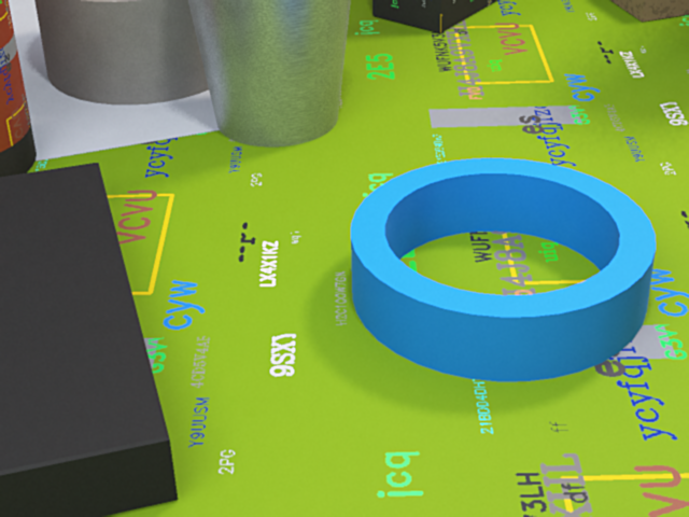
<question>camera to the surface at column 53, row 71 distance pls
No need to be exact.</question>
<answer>54 centimeters.</answer>
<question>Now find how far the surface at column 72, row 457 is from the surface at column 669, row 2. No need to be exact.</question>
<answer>41 centimeters.</answer>
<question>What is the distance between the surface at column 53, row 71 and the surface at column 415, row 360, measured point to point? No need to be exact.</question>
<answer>26 centimeters.</answer>
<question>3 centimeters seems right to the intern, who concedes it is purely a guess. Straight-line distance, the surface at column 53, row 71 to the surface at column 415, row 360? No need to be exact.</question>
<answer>26 centimeters.</answer>
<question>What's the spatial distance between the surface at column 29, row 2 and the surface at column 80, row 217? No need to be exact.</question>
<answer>28 centimeters.</answer>
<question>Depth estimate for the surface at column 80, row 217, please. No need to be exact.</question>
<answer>40 centimeters.</answer>
